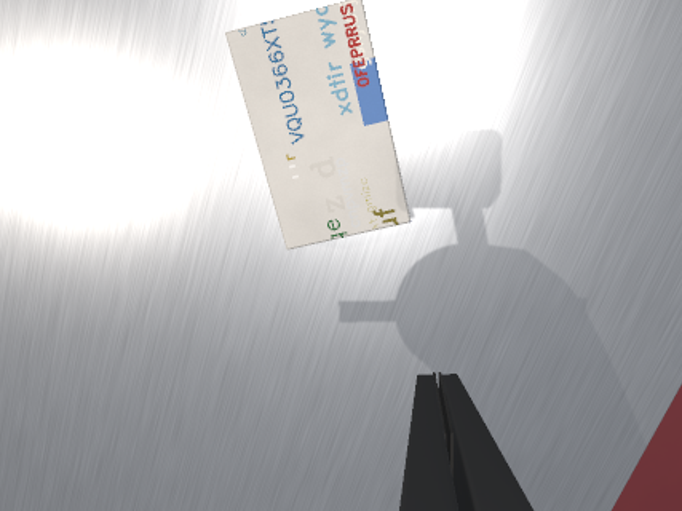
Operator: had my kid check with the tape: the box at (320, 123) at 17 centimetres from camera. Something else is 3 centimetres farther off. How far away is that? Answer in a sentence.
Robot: That would be 20 centimetres.
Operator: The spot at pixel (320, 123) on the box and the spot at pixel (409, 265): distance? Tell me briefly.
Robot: 7.3 centimetres
